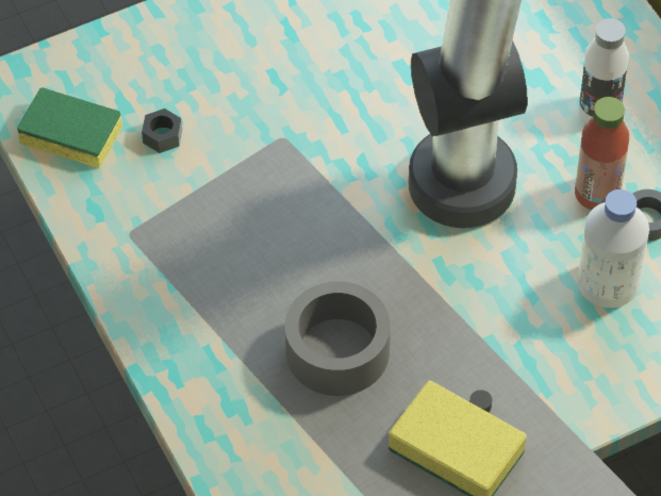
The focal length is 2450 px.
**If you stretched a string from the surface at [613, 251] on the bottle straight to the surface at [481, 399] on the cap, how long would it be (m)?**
0.19

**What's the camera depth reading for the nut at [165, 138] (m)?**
2.54

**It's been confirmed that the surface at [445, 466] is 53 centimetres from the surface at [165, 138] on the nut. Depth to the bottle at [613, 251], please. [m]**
2.59

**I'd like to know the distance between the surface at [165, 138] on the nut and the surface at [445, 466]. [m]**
0.53

